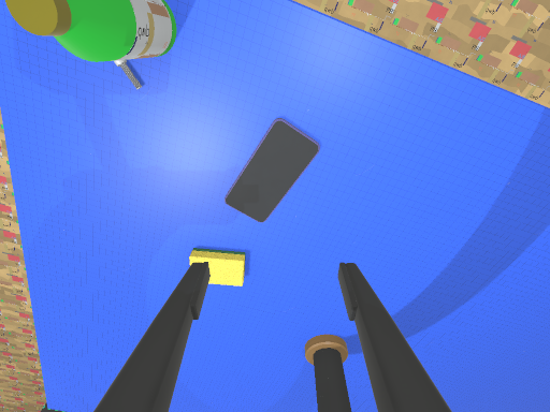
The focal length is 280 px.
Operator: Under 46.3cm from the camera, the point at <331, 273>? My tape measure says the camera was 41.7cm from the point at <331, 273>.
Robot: Yes
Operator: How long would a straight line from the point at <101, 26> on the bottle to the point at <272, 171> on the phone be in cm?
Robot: 20.2cm
